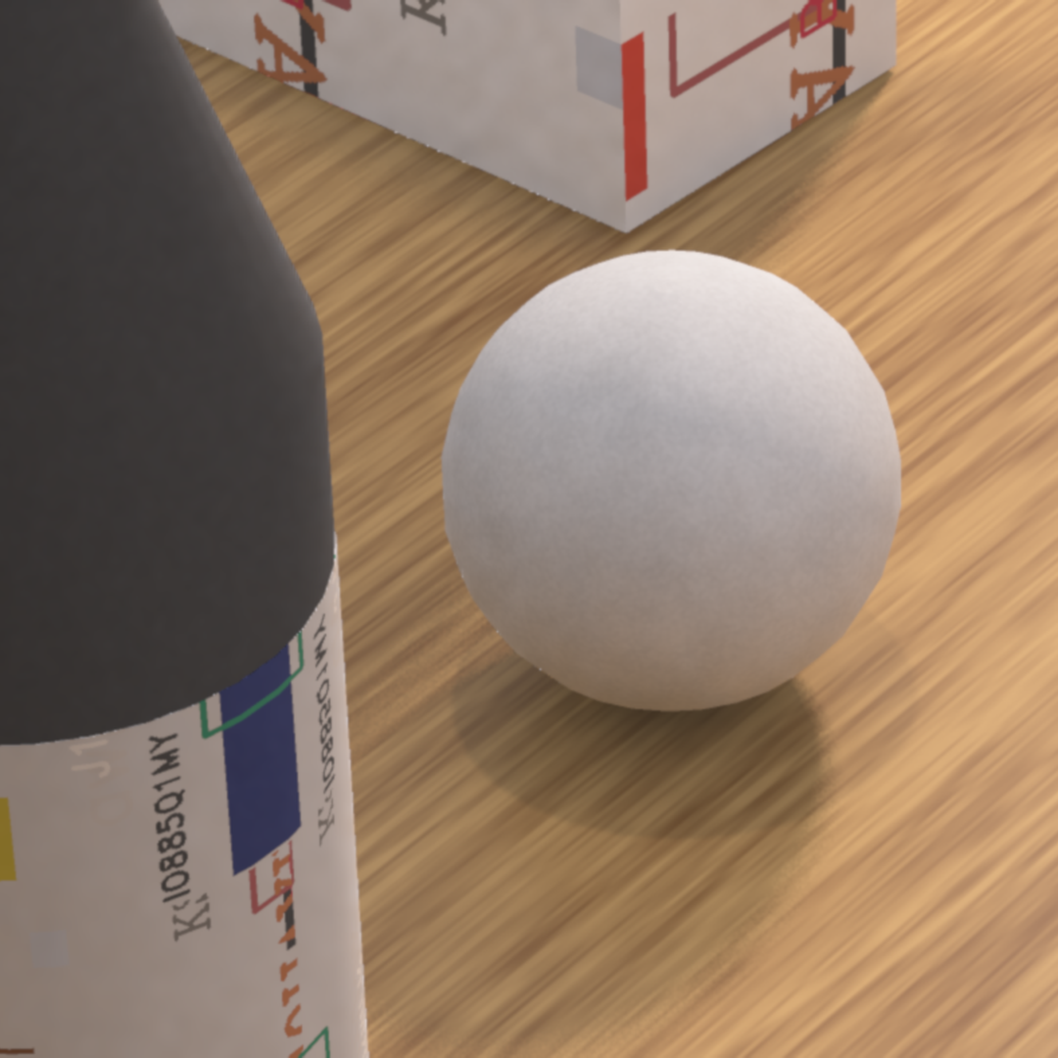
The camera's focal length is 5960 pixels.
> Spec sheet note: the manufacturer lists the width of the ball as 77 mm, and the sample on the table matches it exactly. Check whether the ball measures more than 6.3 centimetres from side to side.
Yes
